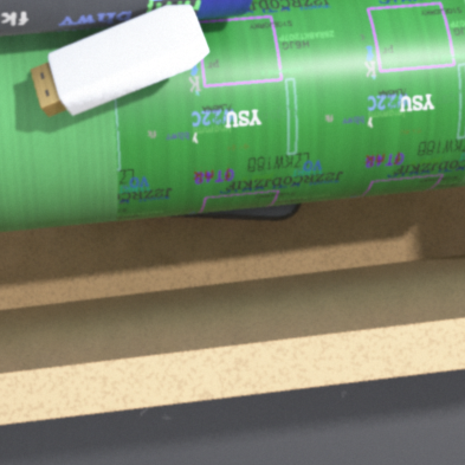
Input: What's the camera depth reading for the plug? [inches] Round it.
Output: 11
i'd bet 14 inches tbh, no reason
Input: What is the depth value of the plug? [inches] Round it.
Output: 11
